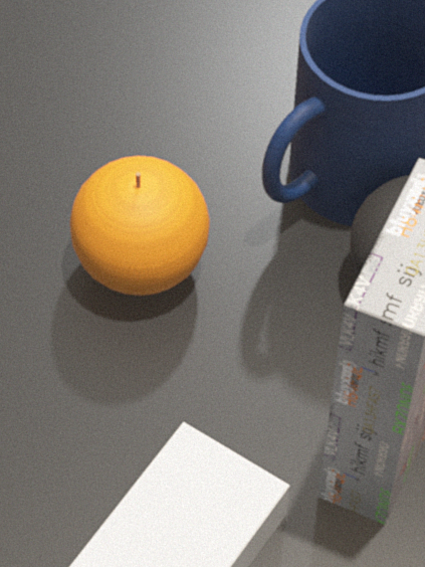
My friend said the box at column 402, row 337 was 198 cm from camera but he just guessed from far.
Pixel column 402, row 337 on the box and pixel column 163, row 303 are 23 cm apart.
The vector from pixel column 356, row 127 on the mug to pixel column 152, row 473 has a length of 21 cm.
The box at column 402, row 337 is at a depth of 73 cm.
